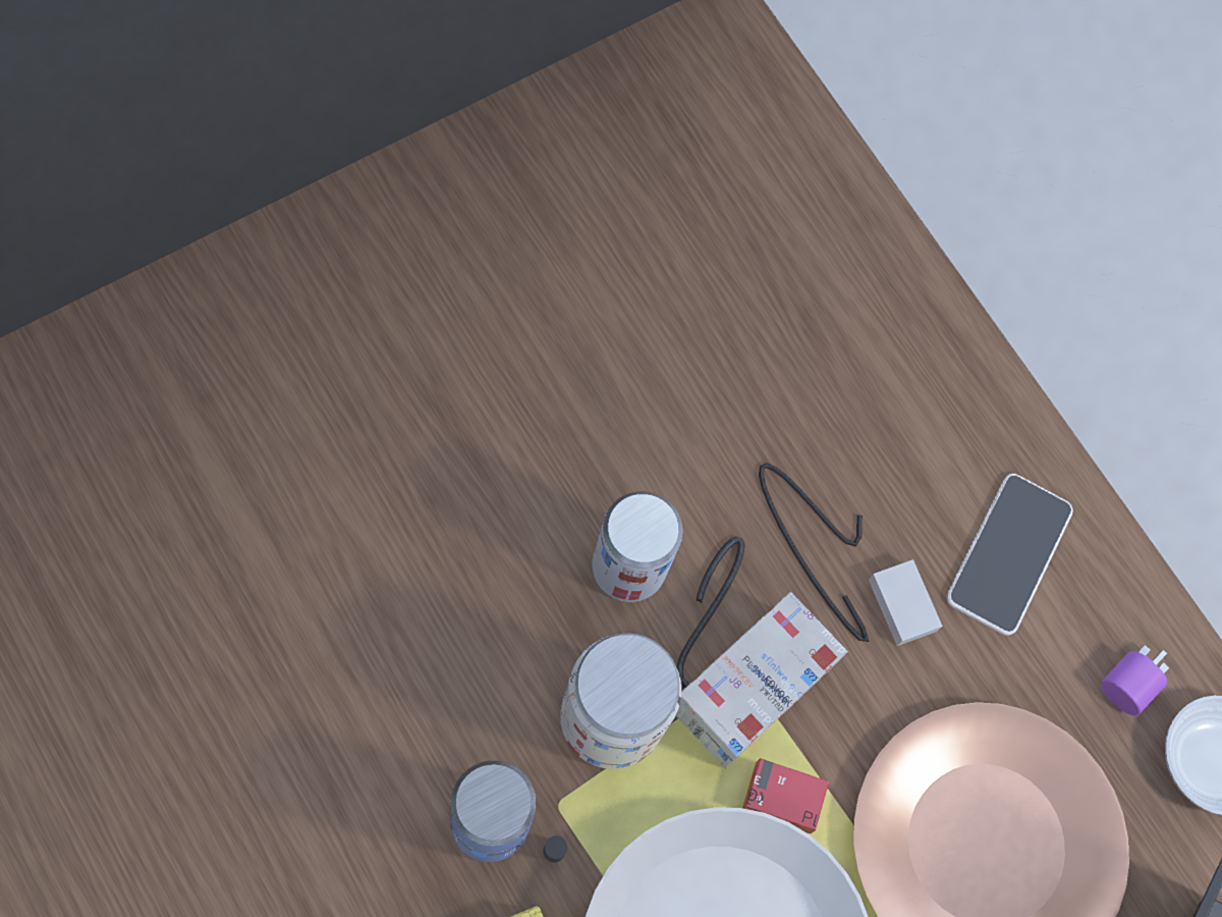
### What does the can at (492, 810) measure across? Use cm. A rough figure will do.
6 cm

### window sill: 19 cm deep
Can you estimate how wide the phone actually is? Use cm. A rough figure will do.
7 cm

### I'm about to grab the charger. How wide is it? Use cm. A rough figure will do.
4 cm

